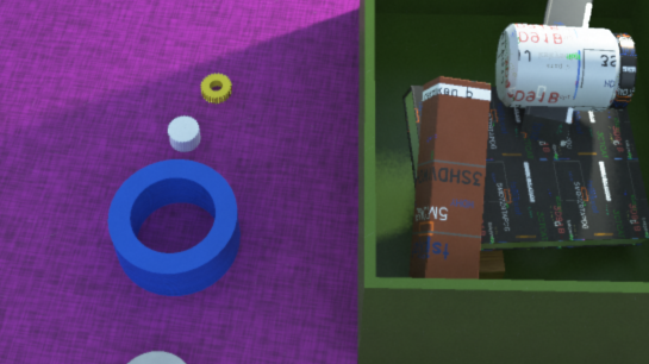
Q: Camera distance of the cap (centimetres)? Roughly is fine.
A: 106 centimetres
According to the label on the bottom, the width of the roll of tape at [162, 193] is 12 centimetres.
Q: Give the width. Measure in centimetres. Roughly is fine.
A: 12 centimetres
